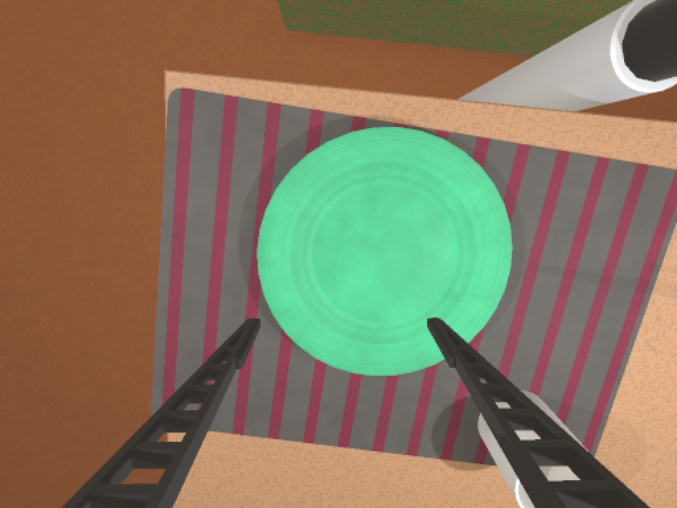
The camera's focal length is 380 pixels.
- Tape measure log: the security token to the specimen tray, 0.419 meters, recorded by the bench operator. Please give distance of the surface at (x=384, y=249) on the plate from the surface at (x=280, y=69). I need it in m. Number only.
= 1.049
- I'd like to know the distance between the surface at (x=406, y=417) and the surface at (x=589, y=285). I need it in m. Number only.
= 0.263
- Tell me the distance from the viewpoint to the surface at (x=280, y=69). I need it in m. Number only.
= 1.238
